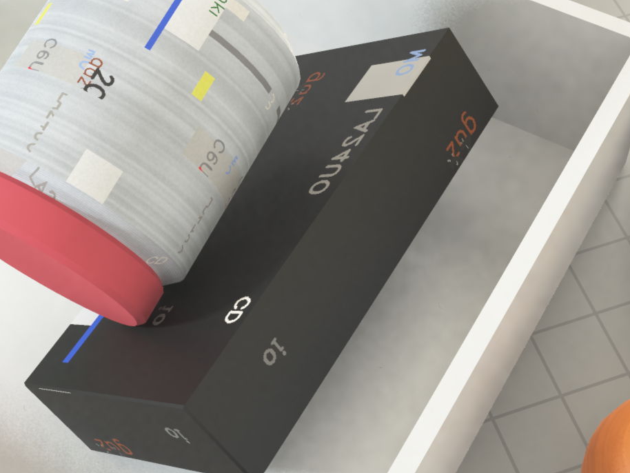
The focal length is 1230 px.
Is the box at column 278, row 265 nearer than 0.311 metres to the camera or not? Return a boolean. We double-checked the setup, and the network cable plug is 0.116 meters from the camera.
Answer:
False
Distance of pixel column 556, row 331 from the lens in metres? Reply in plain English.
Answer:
Close to 0.46 metres.
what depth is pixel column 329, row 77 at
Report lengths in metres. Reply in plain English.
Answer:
It's about 0.457 metres away.
